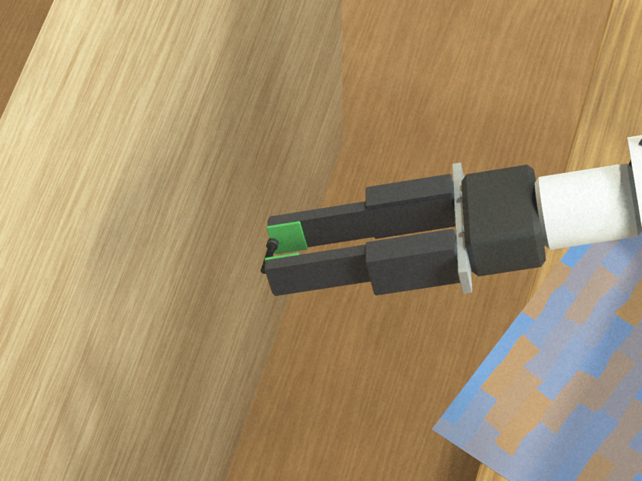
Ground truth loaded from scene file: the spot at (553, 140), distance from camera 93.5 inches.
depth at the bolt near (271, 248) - 49.1 inches
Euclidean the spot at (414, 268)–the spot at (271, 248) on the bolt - 4.1 inches
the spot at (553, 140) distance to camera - 93.5 inches
